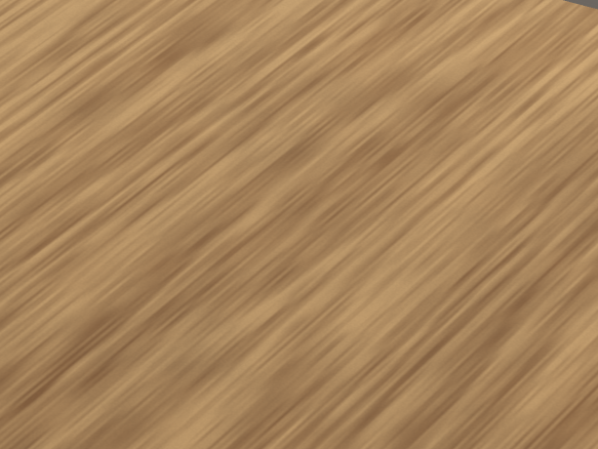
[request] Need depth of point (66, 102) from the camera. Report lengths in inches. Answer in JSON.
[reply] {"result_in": 41}
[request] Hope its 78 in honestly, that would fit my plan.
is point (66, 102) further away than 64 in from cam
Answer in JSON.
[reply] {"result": false}
